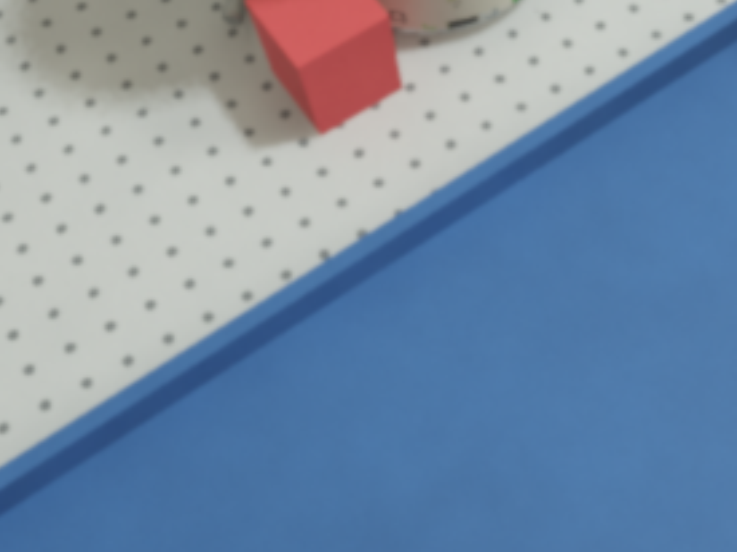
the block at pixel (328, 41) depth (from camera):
0.217 metres.
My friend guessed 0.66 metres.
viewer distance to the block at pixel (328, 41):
0.217 metres.
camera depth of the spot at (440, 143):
0.23 metres.
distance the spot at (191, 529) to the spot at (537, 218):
0.107 metres.
